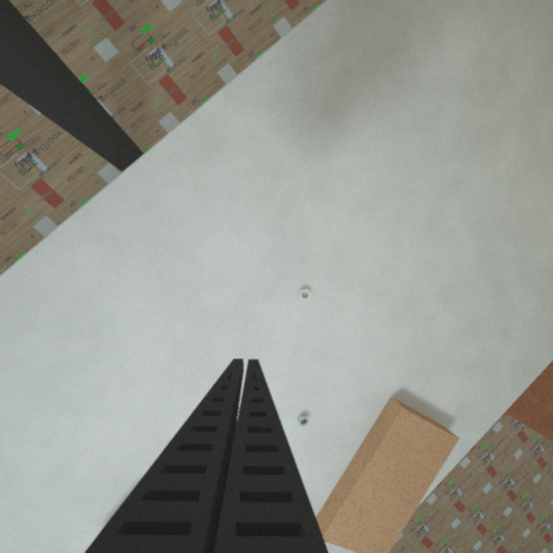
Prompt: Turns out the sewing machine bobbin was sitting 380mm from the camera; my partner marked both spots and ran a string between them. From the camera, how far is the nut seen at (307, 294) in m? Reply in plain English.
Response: Maybe 0.285m.

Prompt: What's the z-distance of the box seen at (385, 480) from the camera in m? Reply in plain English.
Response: About 0.316m.

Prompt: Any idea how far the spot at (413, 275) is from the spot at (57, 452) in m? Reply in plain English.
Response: Estimated: 0.454m.

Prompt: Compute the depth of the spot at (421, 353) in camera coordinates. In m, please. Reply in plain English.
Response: Depth: 0.334m.

